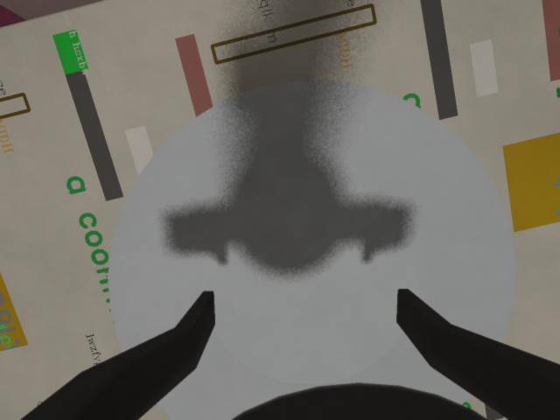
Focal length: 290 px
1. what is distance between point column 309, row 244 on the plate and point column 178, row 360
10.3 cm
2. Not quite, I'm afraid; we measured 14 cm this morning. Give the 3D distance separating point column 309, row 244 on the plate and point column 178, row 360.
14 cm
